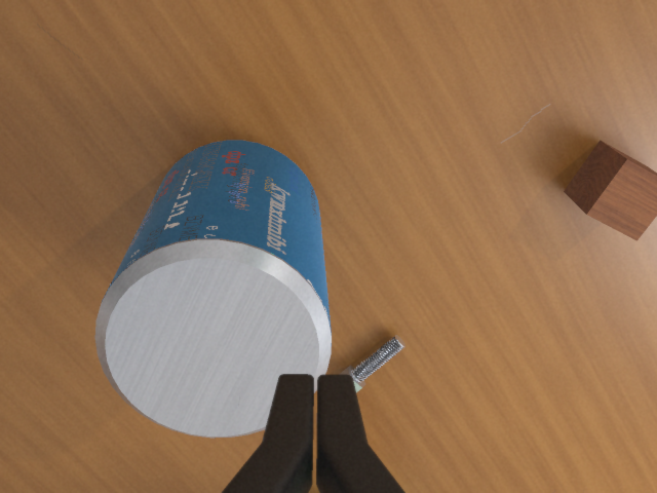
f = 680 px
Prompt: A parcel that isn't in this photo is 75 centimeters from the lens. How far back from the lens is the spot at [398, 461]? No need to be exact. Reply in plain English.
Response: It's roughly 38 centimeters from the lens.

